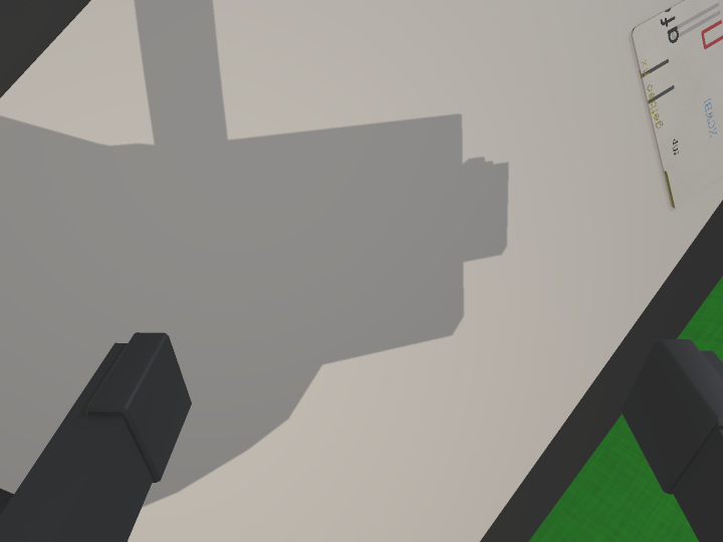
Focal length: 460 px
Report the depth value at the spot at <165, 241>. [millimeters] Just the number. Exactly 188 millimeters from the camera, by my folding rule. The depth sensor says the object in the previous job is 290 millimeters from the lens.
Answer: 188
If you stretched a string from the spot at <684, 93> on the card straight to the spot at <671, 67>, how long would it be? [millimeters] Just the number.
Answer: 19
